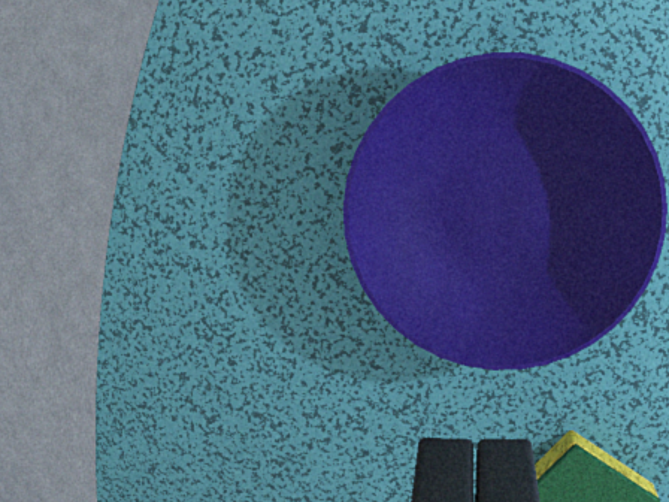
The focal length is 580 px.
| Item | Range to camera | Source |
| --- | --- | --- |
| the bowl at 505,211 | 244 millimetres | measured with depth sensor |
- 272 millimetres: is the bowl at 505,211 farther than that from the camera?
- No.
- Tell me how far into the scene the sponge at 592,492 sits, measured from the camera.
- 255 millimetres.
